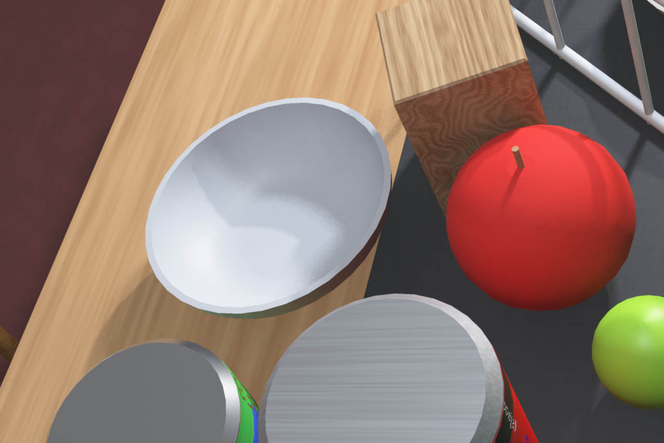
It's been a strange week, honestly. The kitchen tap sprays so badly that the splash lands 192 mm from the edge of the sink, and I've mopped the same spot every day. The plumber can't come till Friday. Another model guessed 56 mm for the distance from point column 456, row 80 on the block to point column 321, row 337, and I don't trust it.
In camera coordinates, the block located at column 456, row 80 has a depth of 438 mm.
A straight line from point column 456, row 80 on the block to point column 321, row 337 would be 131 mm long.
